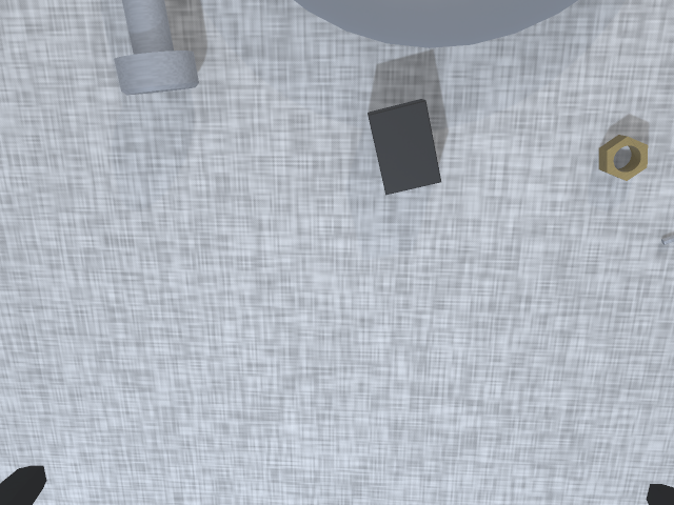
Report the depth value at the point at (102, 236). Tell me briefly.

Looks like 25cm.

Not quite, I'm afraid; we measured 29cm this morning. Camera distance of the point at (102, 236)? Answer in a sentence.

The answer is 29cm.

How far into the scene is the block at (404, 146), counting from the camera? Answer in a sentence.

The camera is 24.4cm from the block at (404, 146).

